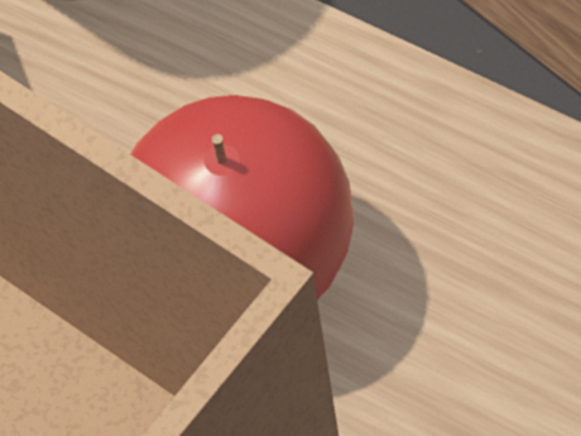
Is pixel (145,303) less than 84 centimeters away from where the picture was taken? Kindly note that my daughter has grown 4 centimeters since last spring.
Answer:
Yes
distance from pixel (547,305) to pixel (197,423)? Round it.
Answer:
16 centimeters
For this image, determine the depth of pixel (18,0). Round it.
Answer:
66 centimeters
